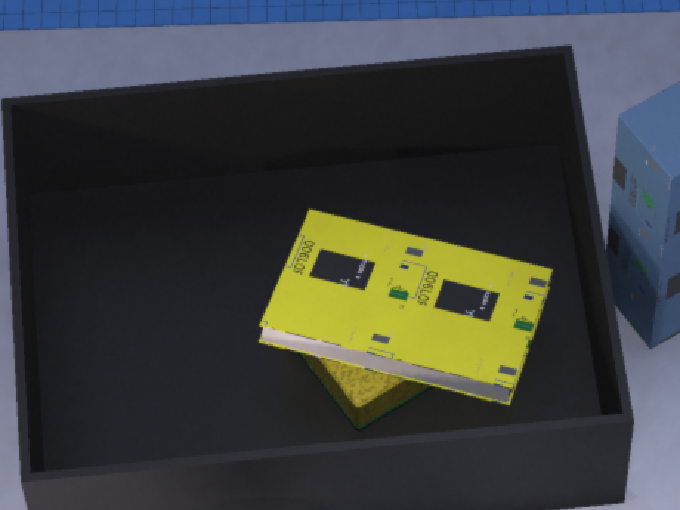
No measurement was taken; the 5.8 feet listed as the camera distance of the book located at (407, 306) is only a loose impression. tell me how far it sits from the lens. 7 feet
